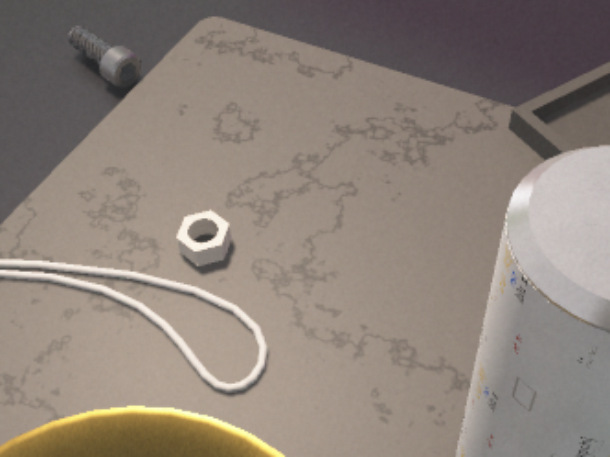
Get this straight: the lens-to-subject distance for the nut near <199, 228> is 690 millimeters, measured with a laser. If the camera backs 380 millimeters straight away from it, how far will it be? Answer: 1070 millimeters
